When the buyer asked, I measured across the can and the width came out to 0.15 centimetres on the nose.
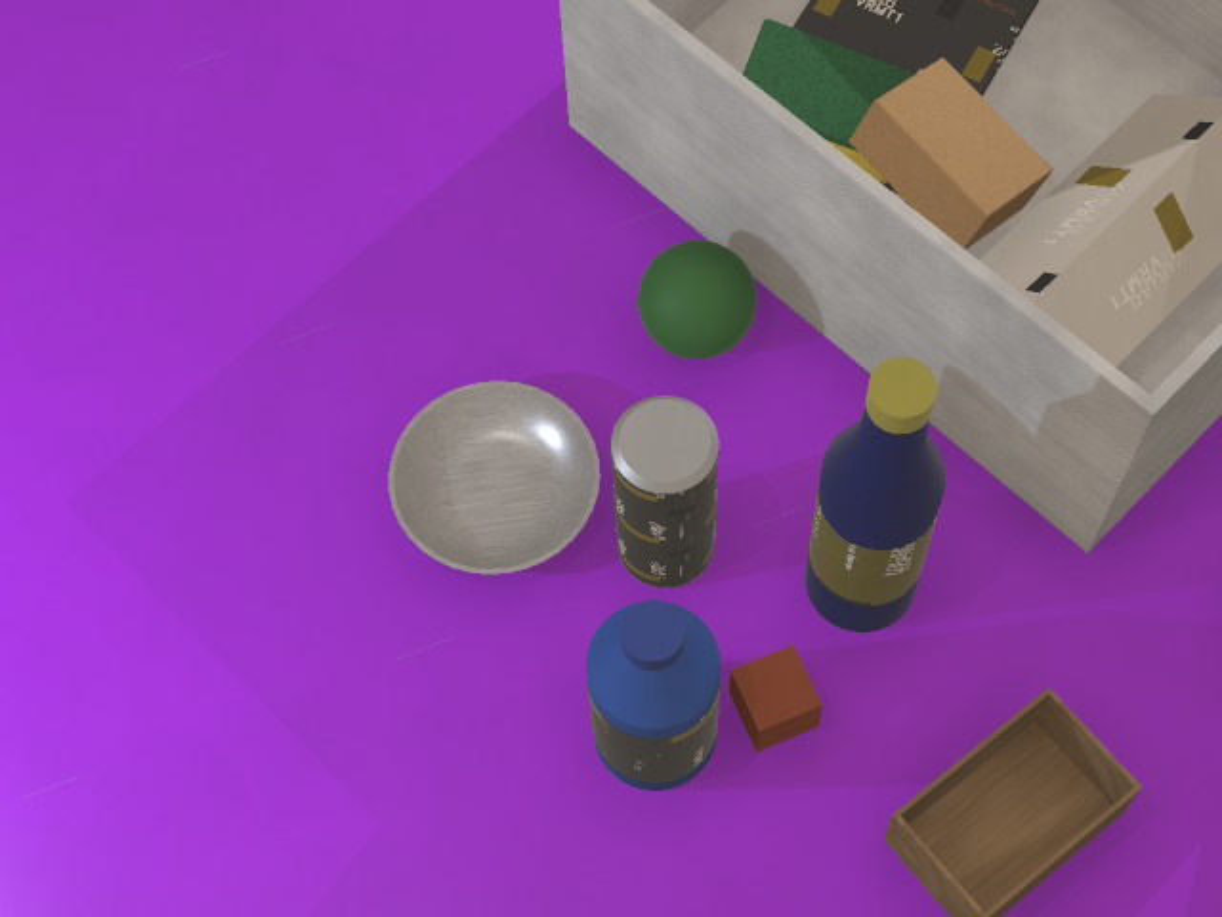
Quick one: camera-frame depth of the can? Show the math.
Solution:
0.15 centimetres can't be right, so I'll go by the picture.
Real size ≈ 5.1 cm
Edge pixels: (613, 491), (716, 491)
Size in the image = 716 - 613 = 103 px
Focal length ≈ 2080 px
Distance = focal length · real size / size in the image = 2080 · 5.1 / 103 = 103.0 cm
